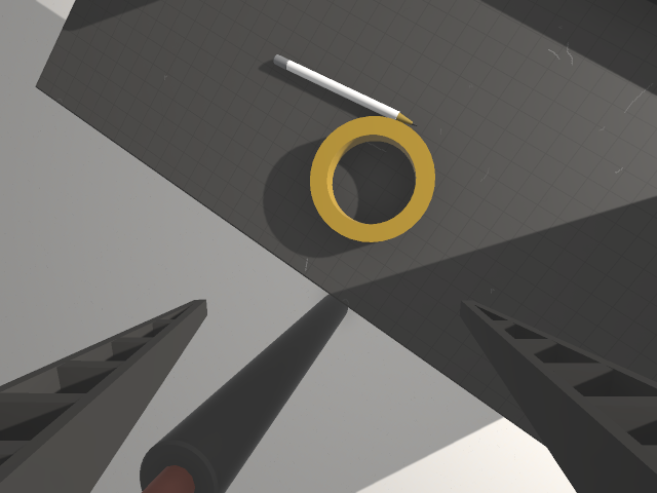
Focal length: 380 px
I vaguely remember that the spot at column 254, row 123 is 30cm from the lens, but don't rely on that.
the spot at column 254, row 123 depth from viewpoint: 36cm
